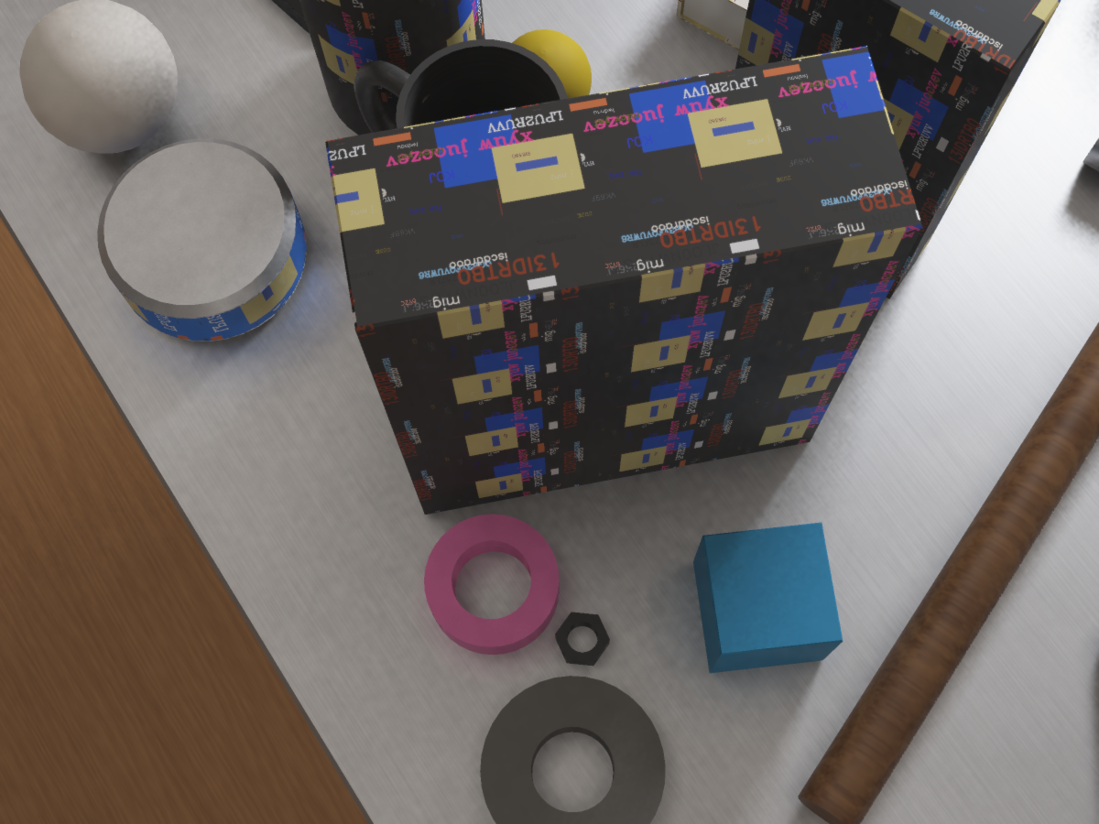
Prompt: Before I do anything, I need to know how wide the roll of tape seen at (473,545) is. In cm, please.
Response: Around 5.4 centimetres

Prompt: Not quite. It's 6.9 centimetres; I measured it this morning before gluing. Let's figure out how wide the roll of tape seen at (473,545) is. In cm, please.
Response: 6.9 centimetres

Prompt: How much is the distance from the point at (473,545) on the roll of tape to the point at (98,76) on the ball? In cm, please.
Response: Around 32.4 centimetres

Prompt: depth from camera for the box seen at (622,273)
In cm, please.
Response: Around 52.5 centimetres

